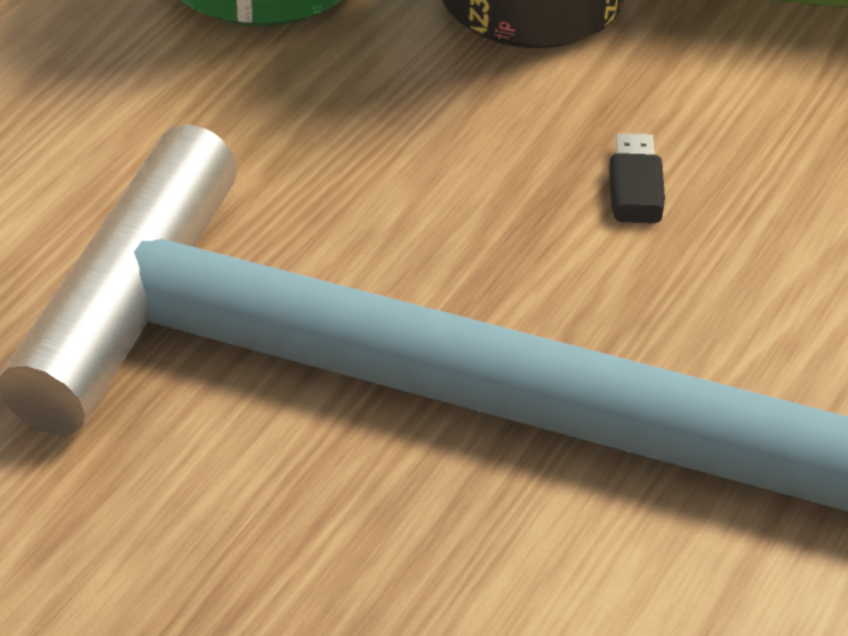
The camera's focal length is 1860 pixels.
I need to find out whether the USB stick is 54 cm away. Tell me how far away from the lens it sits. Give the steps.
Physical size ~ 1.7 cm
Edge pixels: (611, 179), (663, 176)
Size in the image = sqrt((663 - 611)**2 + (179 - 176)**2) = 52 px
Depth = focal length * physical size / size in the image = 1860 * 1.7 / 52 = 60.8 cm
